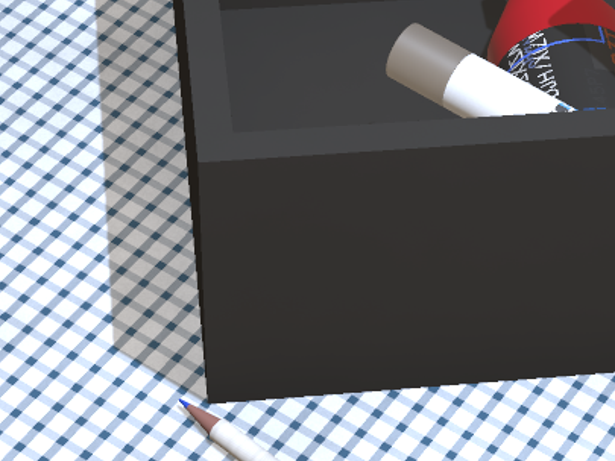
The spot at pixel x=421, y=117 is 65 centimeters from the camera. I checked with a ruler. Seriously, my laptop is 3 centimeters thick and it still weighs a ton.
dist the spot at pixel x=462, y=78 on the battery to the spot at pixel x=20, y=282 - 13.5 centimeters
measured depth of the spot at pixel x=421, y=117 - 65 centimeters
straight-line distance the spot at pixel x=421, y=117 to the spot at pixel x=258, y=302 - 11.9 centimeters
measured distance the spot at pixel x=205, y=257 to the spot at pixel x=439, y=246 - 5.8 centimeters
